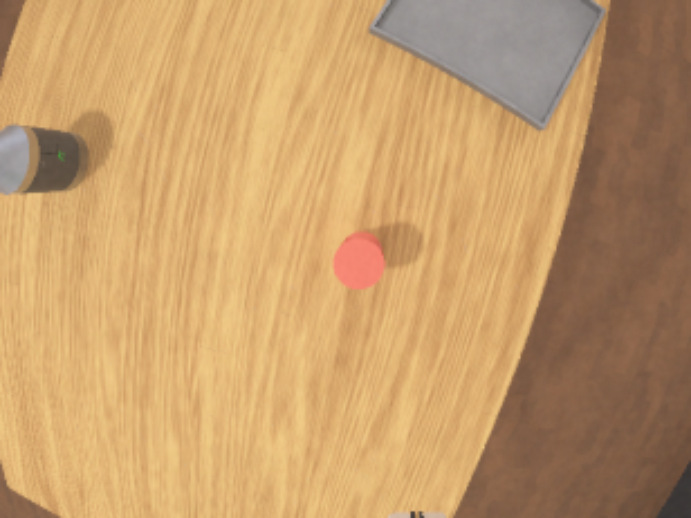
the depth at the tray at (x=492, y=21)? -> 31.7 cm
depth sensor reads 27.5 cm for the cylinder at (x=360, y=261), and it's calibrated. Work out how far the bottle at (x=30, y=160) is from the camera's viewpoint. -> 26 cm
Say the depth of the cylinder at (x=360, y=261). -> 27.5 cm
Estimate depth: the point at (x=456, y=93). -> 31.1 cm
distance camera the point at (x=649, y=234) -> 106 cm
